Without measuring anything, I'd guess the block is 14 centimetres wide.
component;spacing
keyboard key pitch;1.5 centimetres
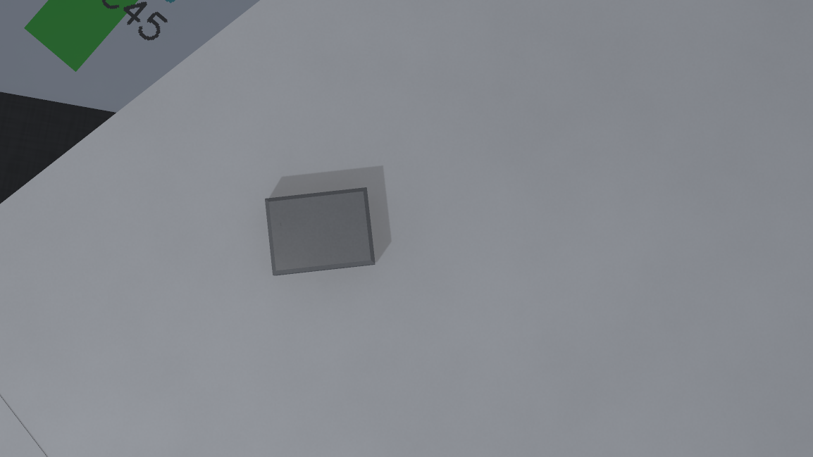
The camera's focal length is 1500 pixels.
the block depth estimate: 49 centimetres.
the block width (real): 3.3 centimetres.
